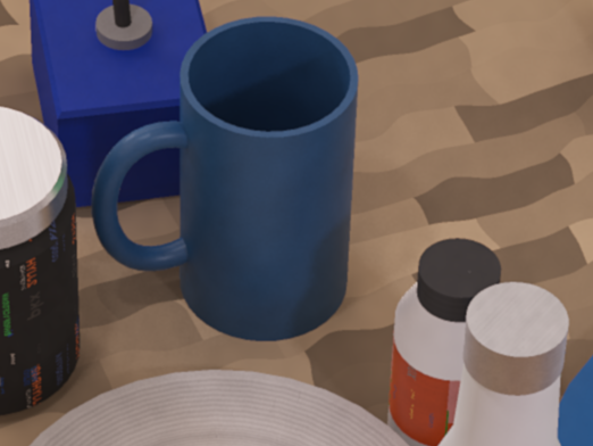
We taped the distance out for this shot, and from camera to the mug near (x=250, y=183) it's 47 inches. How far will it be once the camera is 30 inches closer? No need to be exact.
17 inches
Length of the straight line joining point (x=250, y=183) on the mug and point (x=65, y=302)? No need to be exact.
3 inches
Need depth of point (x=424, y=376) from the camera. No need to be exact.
46 inches
